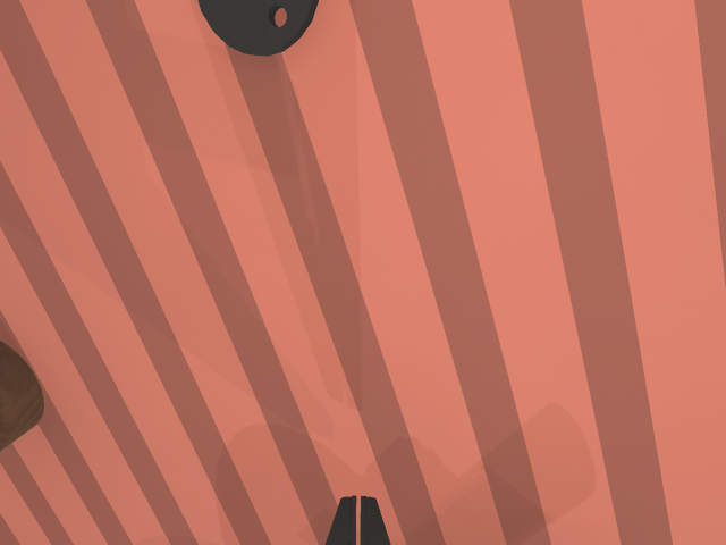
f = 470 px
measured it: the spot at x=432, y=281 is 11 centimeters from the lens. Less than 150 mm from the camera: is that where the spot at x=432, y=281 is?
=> Yes.
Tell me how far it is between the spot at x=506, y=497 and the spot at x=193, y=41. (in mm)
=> 137 mm.
